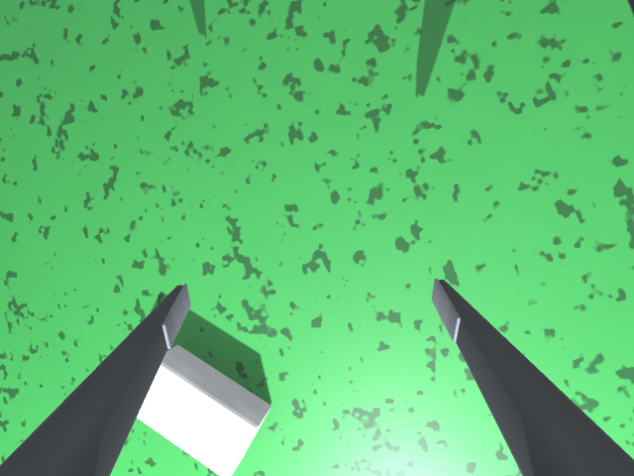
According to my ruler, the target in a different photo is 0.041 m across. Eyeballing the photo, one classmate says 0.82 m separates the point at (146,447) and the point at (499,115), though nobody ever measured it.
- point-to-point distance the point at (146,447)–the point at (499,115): 0.32 m
